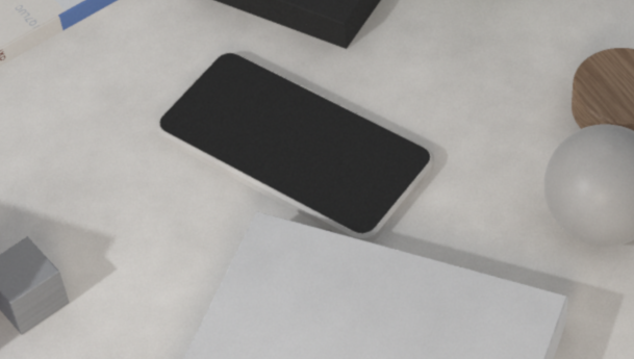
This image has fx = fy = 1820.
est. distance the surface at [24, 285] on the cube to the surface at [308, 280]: 5.5 in
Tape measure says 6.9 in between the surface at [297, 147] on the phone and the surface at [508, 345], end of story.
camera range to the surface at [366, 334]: 34.5 in
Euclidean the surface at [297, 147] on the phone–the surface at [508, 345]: 6.9 in
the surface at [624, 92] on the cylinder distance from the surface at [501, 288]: 5.7 in
